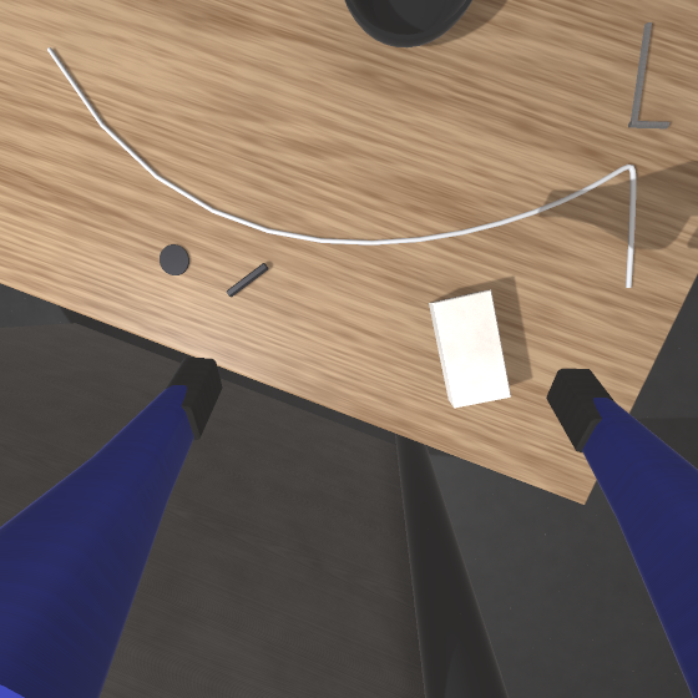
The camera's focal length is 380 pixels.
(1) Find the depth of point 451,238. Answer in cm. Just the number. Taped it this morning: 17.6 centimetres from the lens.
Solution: 17.6
